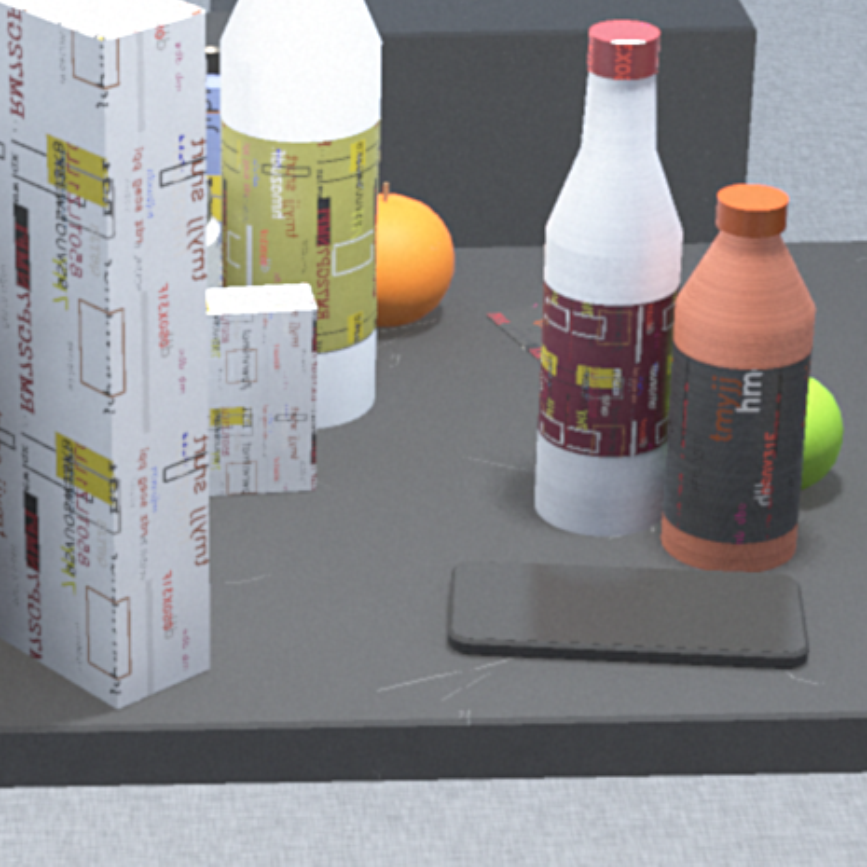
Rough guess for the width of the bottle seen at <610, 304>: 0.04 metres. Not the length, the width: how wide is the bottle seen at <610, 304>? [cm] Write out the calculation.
Depth ≈ 142.3 cm
Edge pixels: (546, 274), (680, 282)
Apparent span = √((680 − 546)² + (282 − 274)²) = 134 px
Focal length ≈ 3210 px
Real span = depth × apparent span ÷ focal length = 142.3 × 134 ÷ 3210 = 5.9 cm
